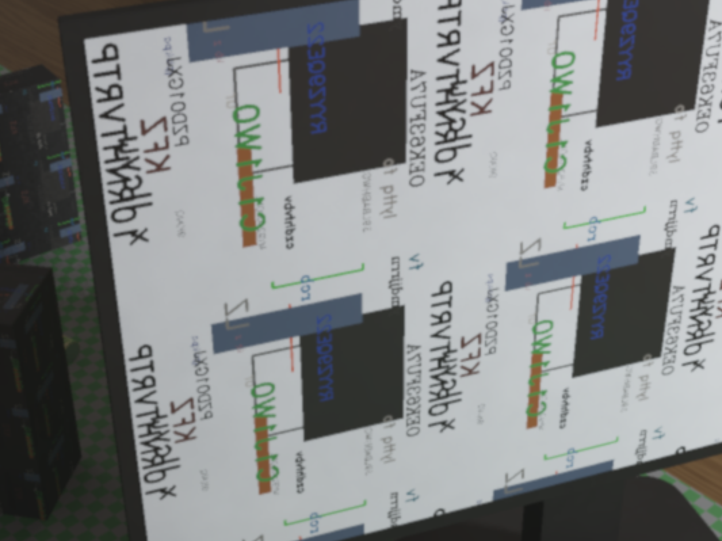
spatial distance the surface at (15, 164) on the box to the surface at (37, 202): 1.8 inches
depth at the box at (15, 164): 45.8 inches
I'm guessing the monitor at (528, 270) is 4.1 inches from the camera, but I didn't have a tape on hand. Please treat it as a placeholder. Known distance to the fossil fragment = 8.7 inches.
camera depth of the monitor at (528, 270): 27.8 inches
